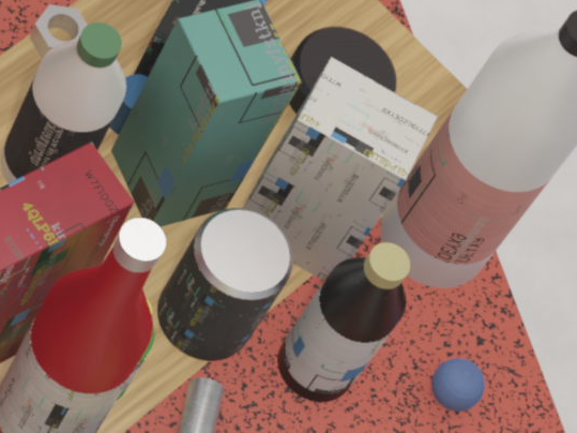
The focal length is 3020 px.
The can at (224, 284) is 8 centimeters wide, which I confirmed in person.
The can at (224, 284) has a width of 8 centimeters.
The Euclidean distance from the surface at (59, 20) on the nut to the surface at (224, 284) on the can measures 34 centimeters.
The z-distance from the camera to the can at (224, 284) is 240 centimeters.
